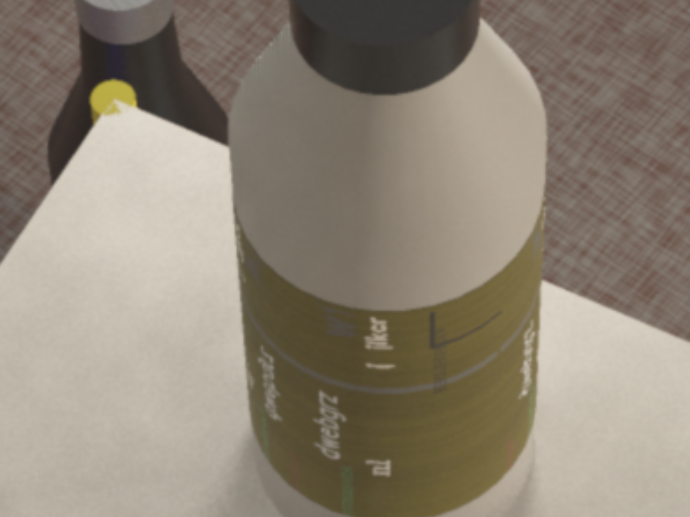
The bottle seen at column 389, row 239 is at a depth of 24.4 inches.
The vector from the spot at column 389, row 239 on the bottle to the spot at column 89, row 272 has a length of 5.3 inches.
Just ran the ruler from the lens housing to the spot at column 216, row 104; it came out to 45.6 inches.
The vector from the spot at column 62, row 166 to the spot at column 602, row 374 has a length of 19.2 inches.
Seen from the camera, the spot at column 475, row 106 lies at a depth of 22.7 inches.
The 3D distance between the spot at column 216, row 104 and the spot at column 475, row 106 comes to 23 inches.
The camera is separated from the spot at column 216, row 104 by 45.6 inches.
